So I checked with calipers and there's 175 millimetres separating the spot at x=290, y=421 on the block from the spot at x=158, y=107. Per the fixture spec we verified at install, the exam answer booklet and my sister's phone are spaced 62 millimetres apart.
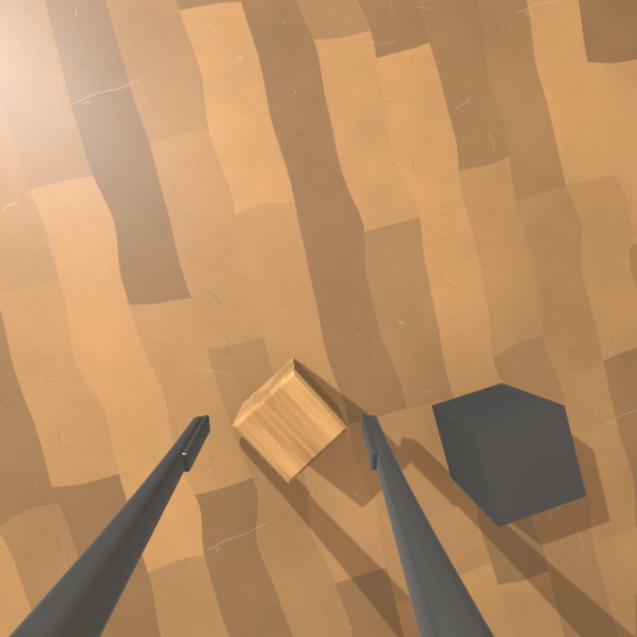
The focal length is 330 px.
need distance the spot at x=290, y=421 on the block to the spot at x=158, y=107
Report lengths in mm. 175 millimetres
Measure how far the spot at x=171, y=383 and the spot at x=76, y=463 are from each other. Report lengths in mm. 65 millimetres
